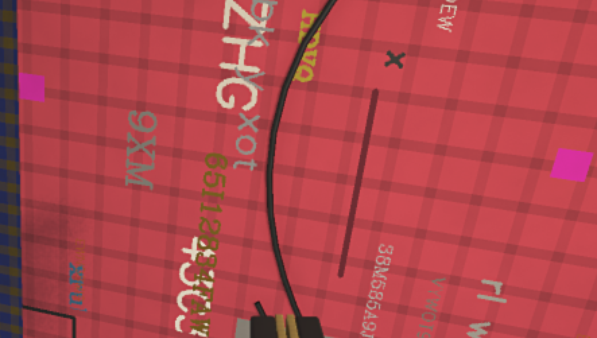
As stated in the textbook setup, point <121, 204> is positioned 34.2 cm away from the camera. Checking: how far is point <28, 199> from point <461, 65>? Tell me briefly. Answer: Straight line: 27.9 cm.
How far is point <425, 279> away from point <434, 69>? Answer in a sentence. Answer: It comes to 12.2 cm.
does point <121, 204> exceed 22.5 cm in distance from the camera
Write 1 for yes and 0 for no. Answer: 1
